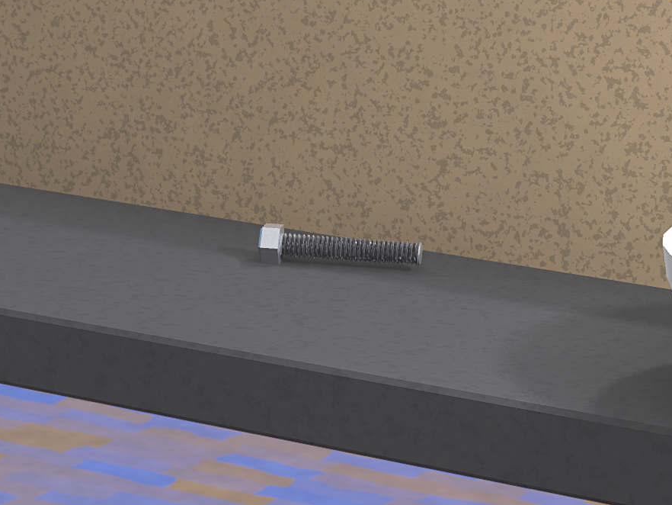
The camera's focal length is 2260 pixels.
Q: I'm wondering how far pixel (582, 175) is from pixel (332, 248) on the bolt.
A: 4.3 inches
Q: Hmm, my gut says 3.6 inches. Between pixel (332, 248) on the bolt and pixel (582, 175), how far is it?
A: 4.3 inches
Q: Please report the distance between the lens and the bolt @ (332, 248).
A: 37.5 inches
